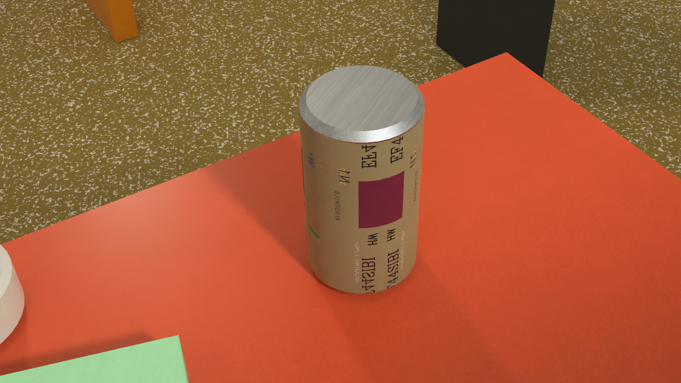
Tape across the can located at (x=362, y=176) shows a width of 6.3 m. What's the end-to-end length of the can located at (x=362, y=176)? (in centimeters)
approx. 13.2 cm
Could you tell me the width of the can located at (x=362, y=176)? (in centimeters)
6.3 m can't be right. It looks like about 6.3 cm.
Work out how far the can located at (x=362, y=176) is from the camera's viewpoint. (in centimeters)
approx. 44.6 cm
